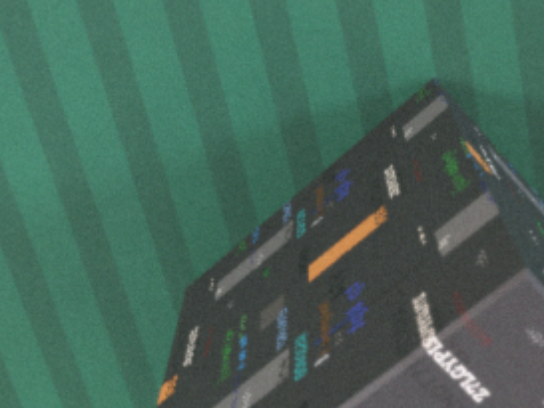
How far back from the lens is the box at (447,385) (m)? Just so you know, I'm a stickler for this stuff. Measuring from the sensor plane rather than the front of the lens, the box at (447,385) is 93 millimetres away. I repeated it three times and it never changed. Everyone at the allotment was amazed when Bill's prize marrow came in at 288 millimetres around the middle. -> The stated value is 0.093 meters.
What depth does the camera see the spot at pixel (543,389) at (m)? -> It's 0.093 meters away.
